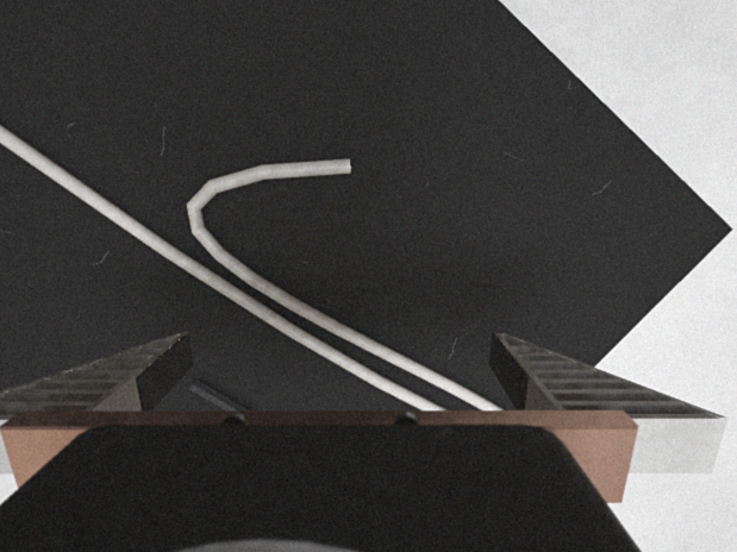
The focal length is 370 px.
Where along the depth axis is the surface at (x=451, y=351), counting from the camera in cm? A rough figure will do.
18
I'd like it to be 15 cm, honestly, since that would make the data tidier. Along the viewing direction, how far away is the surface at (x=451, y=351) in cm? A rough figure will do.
18
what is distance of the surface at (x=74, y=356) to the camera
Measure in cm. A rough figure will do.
18
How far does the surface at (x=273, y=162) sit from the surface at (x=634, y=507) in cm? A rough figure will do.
28
